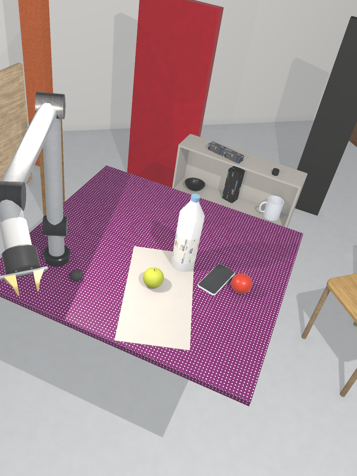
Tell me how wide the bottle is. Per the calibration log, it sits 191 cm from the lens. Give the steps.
Distance from the camera = 191.0 cm (given)
Edges: (176, 230), (200, 234)
Apparent size = sqrt((200 - 176)^2 + (234 - 230)^2) = 24 px
Focal length: about 450 px
Real size = distance from the camera * apparent size / focal length = 191.0 * 24 / 450 = 10.2 cm
